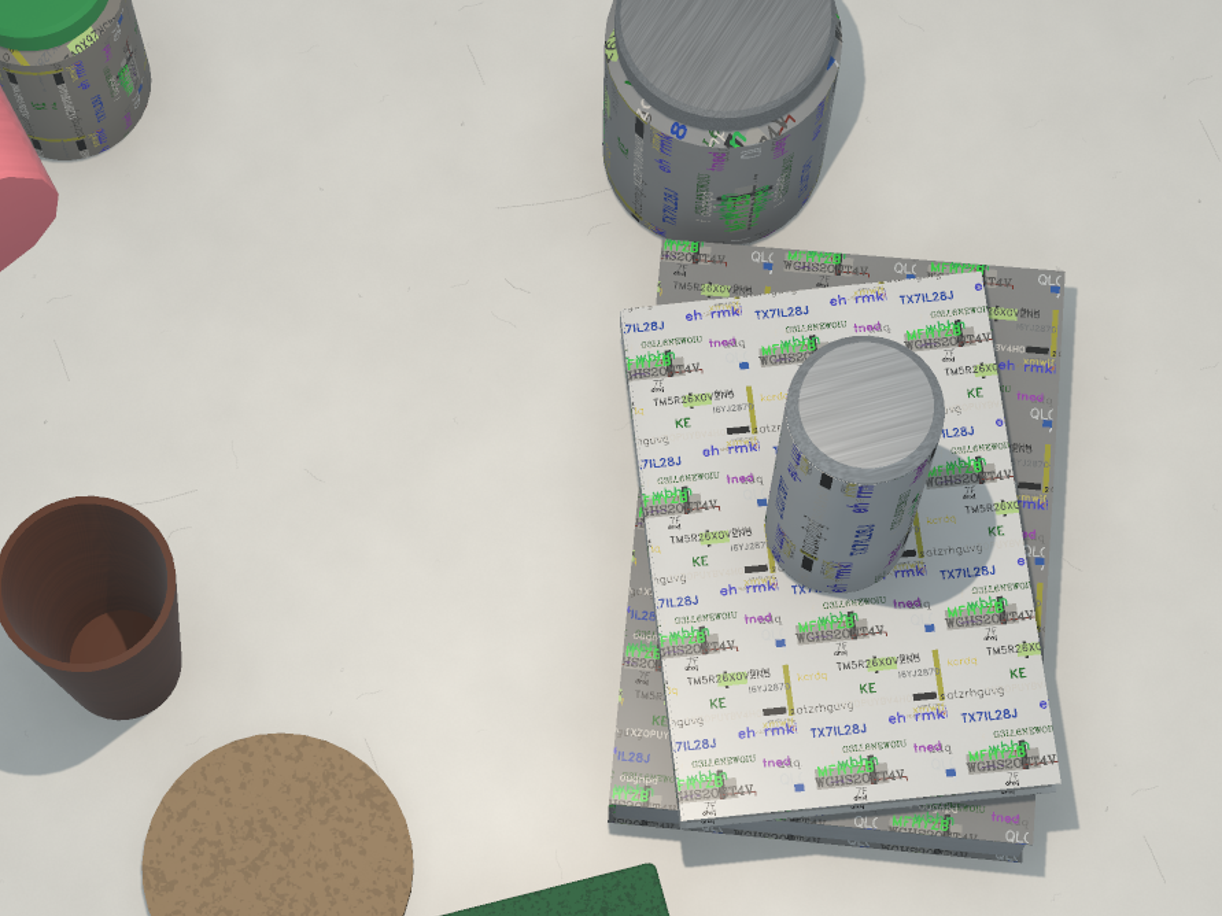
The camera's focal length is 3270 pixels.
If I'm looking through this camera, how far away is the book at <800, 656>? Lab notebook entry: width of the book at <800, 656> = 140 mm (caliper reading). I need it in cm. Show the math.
Actual span ≈ 14.0 cm (given)
Endpoints: (650, 573), (1021, 528)
Span in the image = √((1021 − 650)² + (573 − 528)²) = 374 px
Depth = focal length × actual span / span in the image = 3270 × 14.0 / 374 = 122.4 cm
